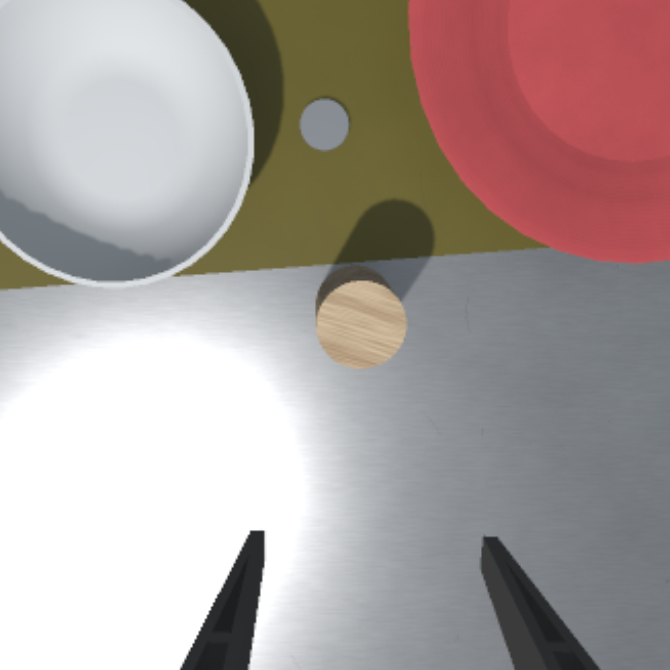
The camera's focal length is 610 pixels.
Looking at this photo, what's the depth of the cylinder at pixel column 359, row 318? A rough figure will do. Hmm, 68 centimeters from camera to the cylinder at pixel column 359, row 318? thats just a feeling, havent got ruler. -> 29 centimeters.
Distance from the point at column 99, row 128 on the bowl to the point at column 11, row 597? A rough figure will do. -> 29 centimeters.
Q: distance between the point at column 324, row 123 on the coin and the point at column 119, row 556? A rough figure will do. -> 29 centimeters.
